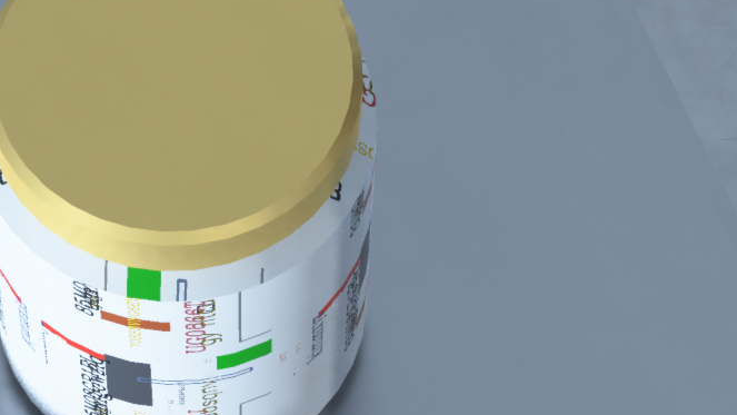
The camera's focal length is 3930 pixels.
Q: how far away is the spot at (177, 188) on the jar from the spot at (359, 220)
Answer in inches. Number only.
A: 1.9
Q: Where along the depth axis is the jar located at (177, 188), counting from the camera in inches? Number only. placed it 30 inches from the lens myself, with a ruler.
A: 30
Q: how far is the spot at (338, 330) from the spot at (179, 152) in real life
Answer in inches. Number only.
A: 3.1
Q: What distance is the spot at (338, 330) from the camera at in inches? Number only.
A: 32.6
